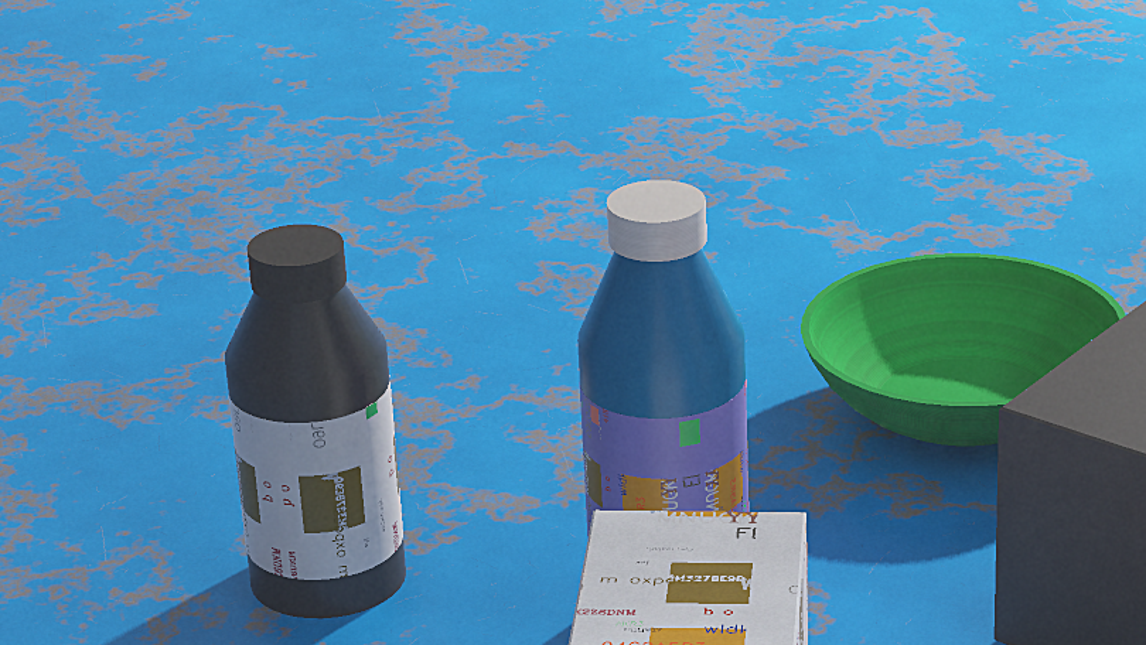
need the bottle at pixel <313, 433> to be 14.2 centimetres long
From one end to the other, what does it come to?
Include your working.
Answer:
Depth ≈ 105.6 cm
Edges: (293, 226), (332, 617)
Size in the image = sqrt((332 - 293)^2 + (617 - 226)^2) = 393 px
Focal length ≈ 3290 px
Actual size = depth * size in the image / focal length = 105.6 * 393 / 3290 = 12.6 cm
